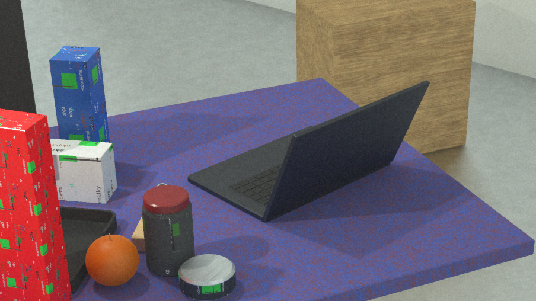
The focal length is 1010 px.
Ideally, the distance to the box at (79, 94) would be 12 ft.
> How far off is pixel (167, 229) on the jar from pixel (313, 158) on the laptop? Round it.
1 ft
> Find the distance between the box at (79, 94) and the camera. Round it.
6 ft
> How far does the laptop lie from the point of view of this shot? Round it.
5 ft
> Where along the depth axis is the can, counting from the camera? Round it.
5 ft
